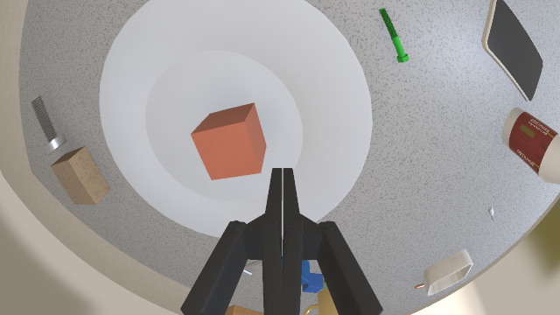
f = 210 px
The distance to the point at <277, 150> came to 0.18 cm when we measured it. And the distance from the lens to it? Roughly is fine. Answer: It looks closer to 0.18 m, so I'd double-check that 0.18 cm.
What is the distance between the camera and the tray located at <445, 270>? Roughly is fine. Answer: 0.28 m.
